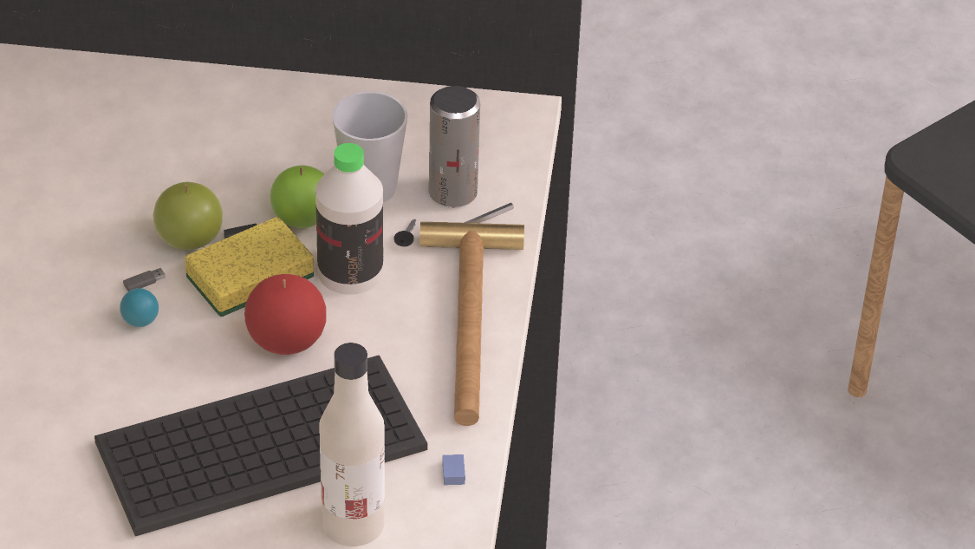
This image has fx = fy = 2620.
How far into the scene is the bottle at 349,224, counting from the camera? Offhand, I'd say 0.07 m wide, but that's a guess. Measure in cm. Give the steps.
Real span ≈ 6.7 cm
Edges: (316, 218), (382, 218)
Span in pixels = 382 − 316 = 66 px
Distance from the camera = focal length × real span / span in pixels = 2620 × 6.7 / 66 = 266.0 cm
